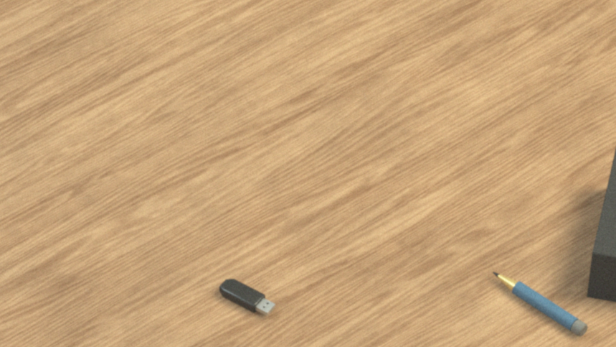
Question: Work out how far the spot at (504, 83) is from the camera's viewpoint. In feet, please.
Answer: 9.3 ft

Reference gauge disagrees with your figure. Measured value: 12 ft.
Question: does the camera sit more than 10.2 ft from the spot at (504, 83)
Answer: yes

